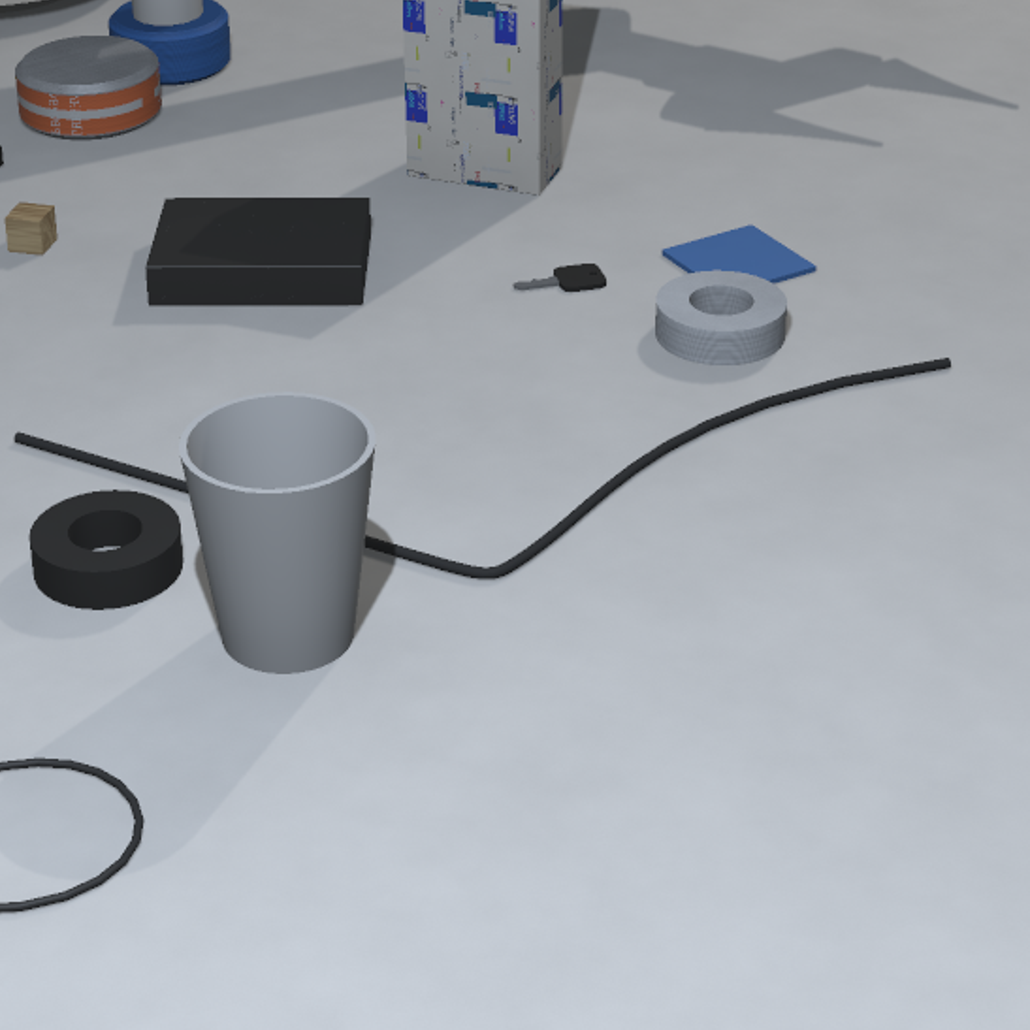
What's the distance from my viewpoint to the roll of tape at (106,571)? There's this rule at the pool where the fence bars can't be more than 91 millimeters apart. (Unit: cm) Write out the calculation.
Physical span ≈ 6.4 cm
Edge pixels: (31, 549), (181, 549)
Span in pixels = 181 - 31 = 150 px
Focal length ≈ 2570 px
Distance = focal length × physical span / span in pixels = 2570 × 6.4 / 150 = 109.7 cm
